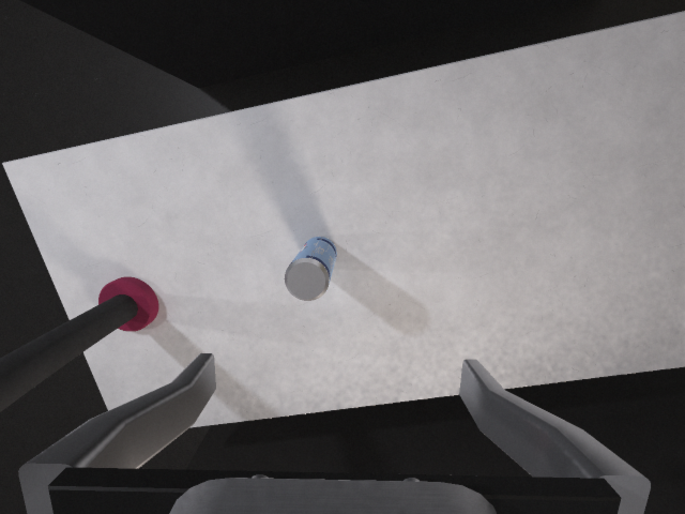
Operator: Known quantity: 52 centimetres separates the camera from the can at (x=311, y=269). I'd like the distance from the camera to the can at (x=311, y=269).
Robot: 52 centimetres
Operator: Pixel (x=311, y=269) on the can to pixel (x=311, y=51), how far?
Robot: 137.2 centimetres
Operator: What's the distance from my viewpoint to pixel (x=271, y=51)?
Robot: 141.6 centimetres
